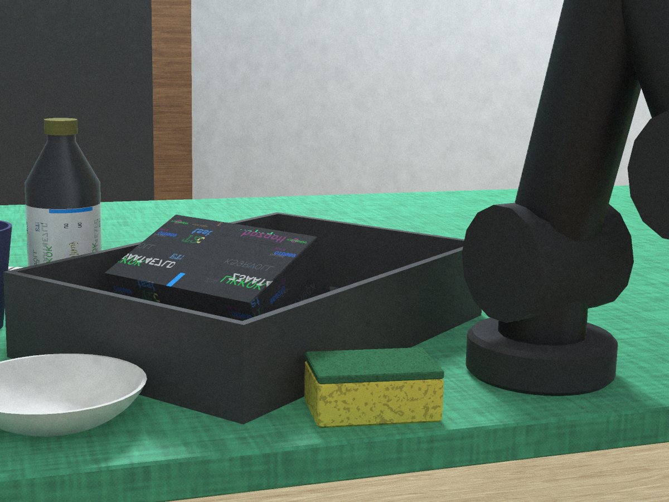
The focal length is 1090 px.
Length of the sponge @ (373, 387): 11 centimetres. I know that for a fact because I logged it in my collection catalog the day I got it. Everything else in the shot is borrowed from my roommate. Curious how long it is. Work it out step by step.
Physical size ≈ 11.0 cm (from the question)
Answer: 11.0 cm
